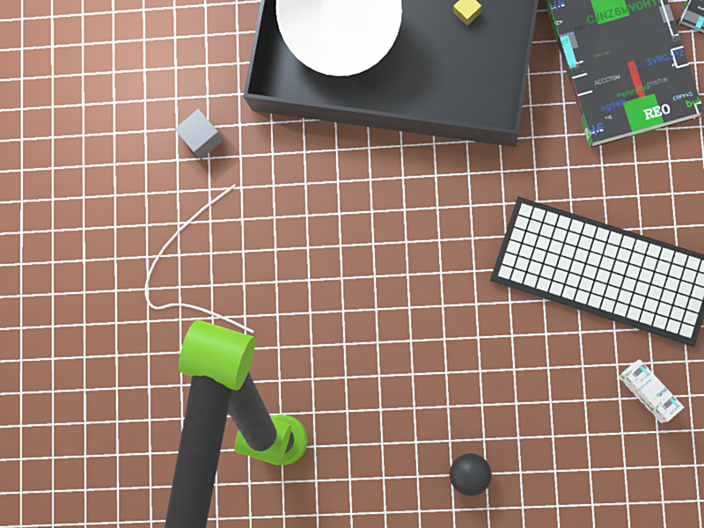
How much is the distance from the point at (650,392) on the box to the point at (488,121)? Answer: 0.46 meters
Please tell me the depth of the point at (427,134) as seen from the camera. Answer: 1.8 meters
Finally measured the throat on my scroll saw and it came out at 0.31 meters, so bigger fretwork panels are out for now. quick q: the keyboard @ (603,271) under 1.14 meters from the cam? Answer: nope
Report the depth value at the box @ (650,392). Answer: 1.65 meters
